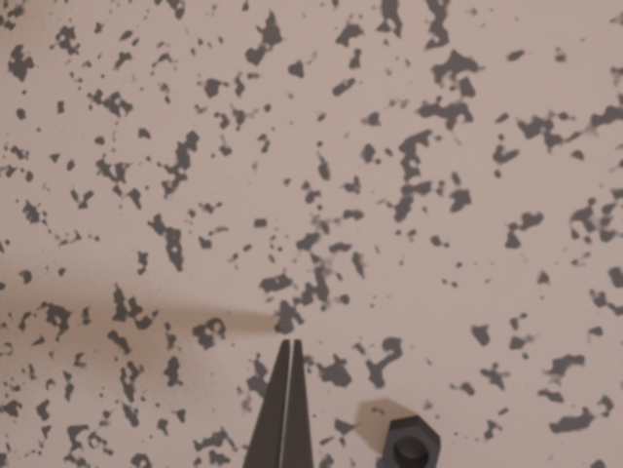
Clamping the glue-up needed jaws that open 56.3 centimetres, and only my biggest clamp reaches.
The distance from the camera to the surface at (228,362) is 13.4 centimetres.
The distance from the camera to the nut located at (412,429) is 11.5 centimetres.
